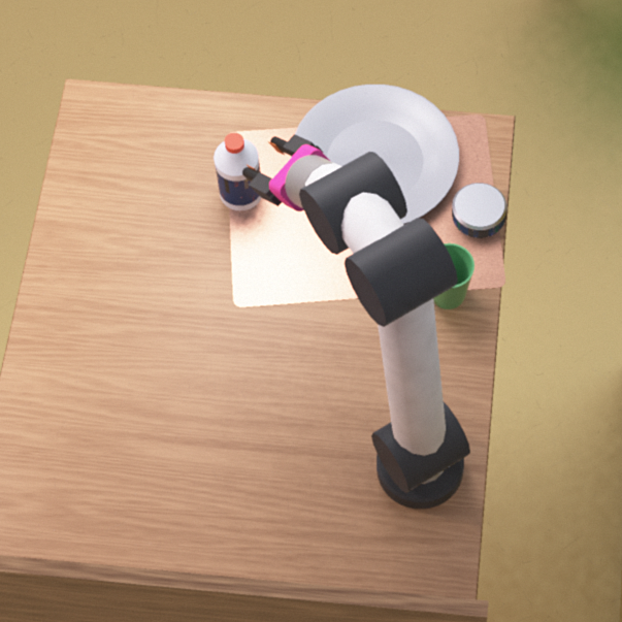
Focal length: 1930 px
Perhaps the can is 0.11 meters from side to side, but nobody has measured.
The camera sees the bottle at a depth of 2.93 meters.
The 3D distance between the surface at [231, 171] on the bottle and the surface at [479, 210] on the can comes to 0.39 meters.
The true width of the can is 0.08 meters.
